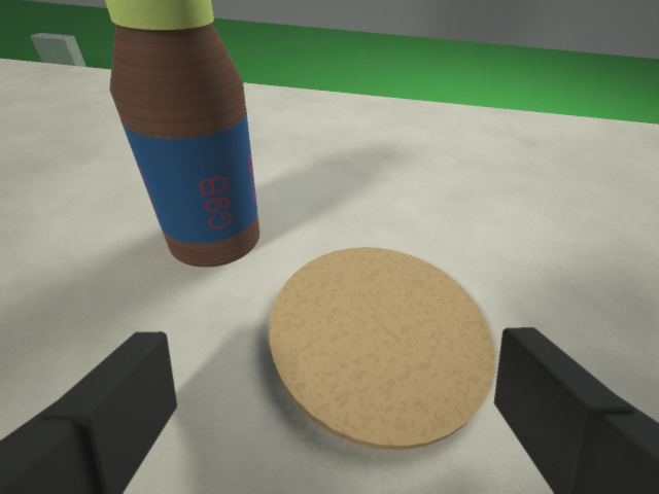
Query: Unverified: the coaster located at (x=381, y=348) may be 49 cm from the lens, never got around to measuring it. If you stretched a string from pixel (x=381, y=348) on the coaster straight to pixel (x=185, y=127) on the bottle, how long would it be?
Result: Close to 10.2 cm.
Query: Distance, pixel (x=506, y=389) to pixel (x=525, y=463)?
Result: Estimated: 2.9 cm.
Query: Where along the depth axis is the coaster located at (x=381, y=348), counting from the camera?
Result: Roughly 12.6 cm from the viewpoint.
